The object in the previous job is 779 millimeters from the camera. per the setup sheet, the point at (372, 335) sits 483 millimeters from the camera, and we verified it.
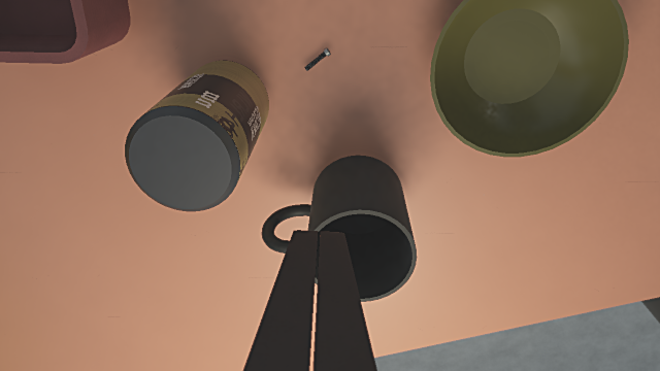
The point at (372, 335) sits 483 millimeters from the camera.
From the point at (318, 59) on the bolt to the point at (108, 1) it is 147 millimeters.
